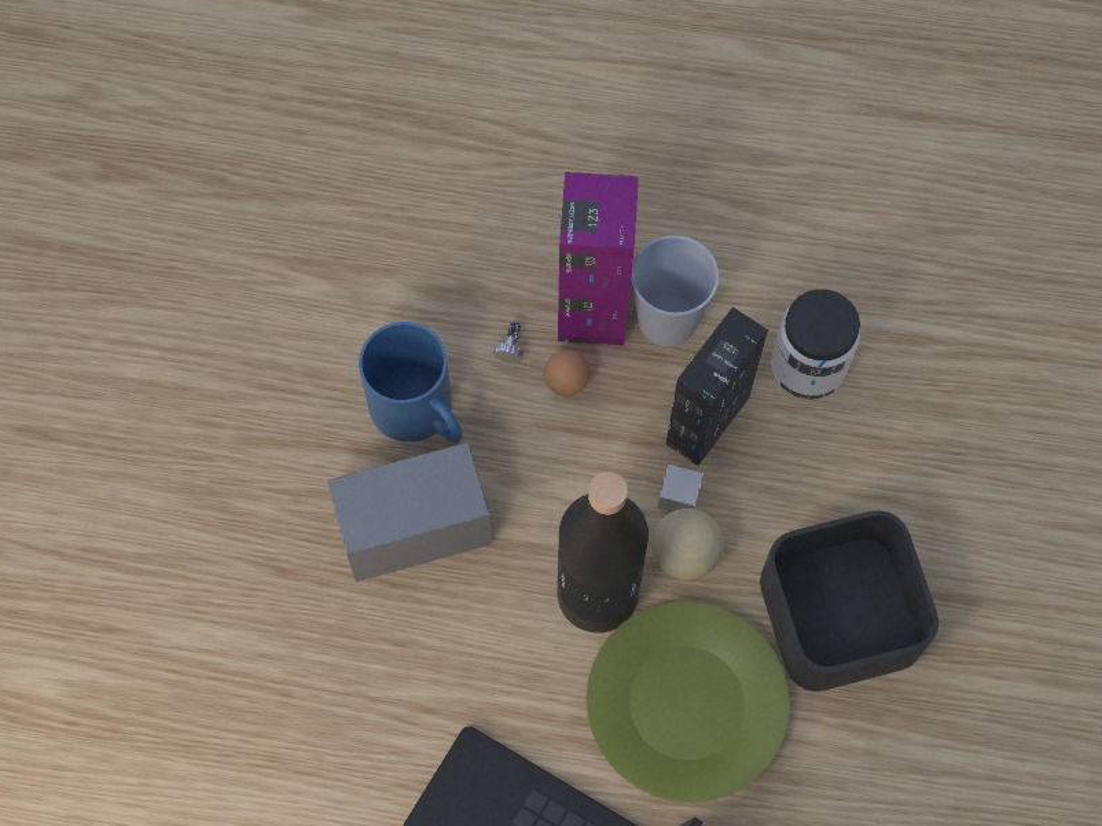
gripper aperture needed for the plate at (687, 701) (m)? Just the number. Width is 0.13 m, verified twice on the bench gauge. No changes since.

0.13

